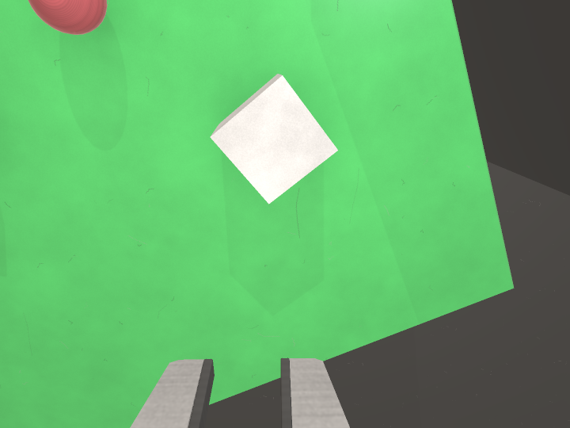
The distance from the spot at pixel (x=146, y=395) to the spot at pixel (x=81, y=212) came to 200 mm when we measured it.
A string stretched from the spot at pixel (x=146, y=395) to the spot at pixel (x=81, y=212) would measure 200 mm.
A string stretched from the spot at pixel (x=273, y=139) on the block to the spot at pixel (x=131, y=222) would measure 150 mm.
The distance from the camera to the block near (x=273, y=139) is 227 mm.
